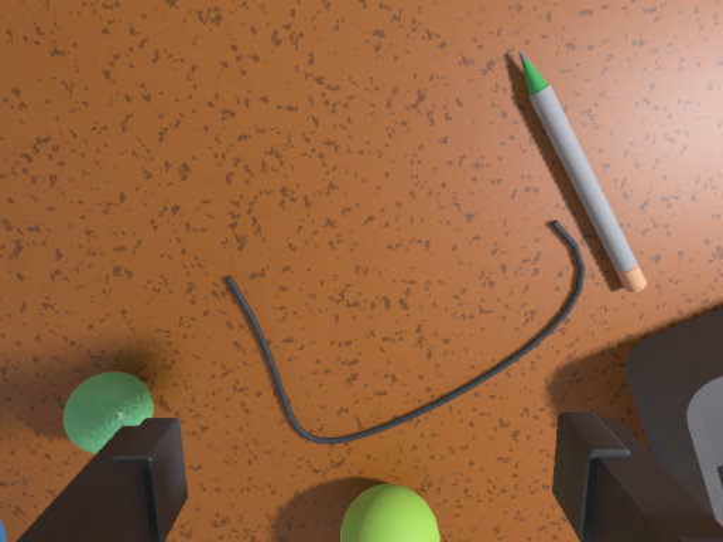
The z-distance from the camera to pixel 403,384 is 0.287 meters.
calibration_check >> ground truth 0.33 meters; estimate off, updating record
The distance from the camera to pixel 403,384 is 0.33 meters.
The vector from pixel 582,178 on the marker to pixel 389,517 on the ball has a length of 0.236 meters.
